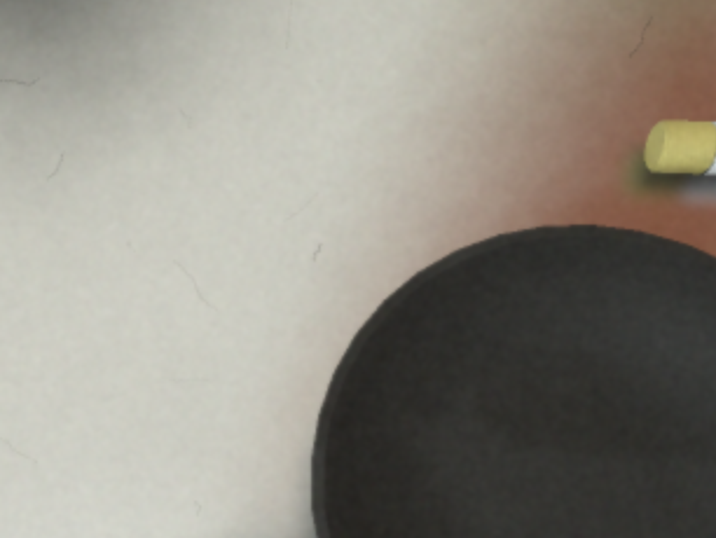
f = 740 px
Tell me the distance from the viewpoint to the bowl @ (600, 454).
approx. 204 mm
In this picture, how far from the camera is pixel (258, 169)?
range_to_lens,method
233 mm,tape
233 mm
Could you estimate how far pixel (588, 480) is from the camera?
approx. 202 mm
